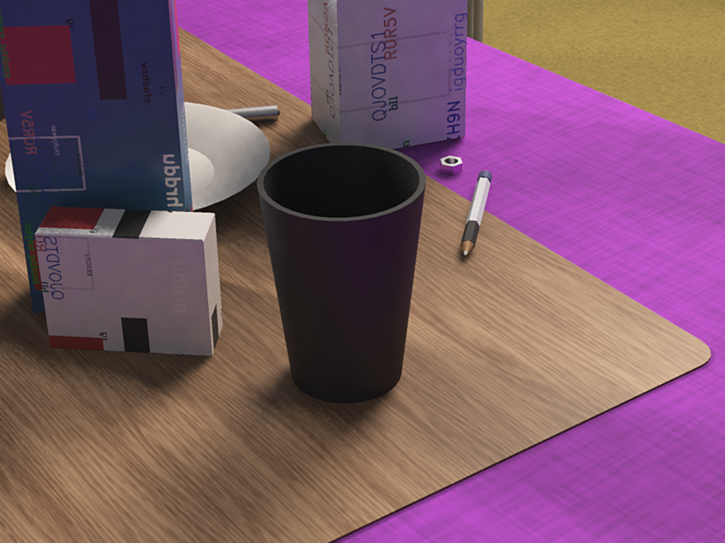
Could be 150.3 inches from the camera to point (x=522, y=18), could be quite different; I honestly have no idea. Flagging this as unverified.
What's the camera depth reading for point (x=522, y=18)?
Approximately 118.9 inches
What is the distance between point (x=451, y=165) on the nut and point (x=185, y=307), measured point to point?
Approximately 9.9 inches
